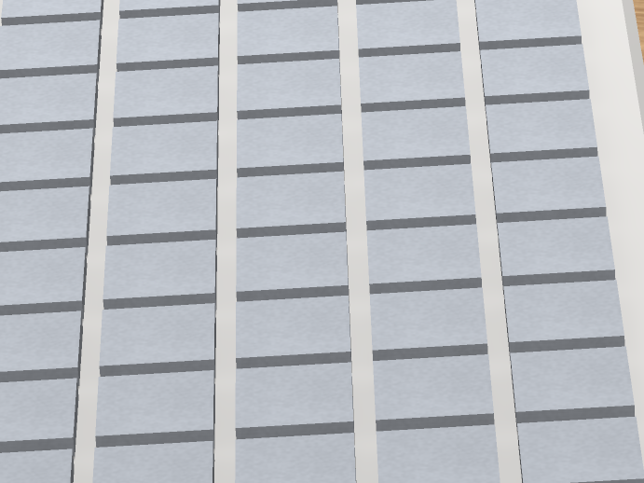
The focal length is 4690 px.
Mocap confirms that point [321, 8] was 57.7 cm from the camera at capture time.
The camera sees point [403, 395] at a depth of 49.3 cm.
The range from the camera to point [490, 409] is 49 cm.
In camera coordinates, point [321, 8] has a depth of 57.7 cm.
